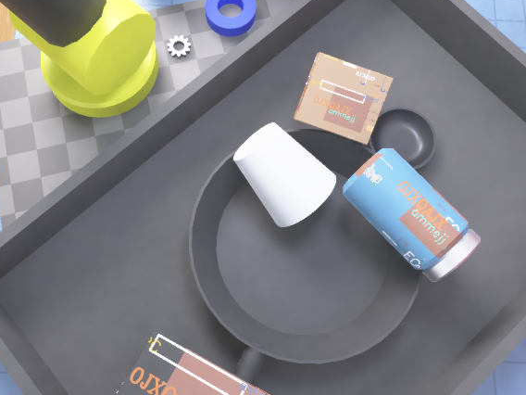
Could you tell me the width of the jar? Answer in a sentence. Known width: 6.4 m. I think there's been a mix-up: it looks like 6.4 centimeters, not 6.4 m.
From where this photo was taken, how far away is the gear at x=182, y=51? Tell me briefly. Maybe 68.3 centimeters.
